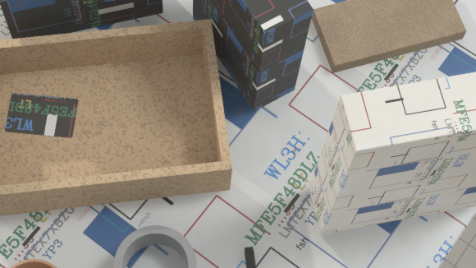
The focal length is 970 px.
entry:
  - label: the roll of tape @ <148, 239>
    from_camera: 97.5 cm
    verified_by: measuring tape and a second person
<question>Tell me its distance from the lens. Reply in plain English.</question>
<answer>The roll of tape @ <148, 239> sits 97.5 cm from the camera.</answer>
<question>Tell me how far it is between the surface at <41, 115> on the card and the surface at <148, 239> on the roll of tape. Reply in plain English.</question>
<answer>The 3D distance between the surface at <41, 115> on the card and the surface at <148, 239> on the roll of tape comes to 18.8 cm.</answer>
